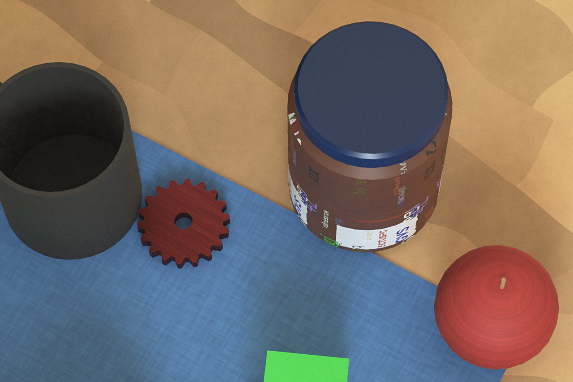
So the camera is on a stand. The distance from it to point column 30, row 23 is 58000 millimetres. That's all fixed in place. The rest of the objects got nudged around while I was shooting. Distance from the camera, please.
About 1148 millimetres, going by the photo. Is 58000 millimetres a typo?
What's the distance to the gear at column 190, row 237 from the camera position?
1082 millimetres.
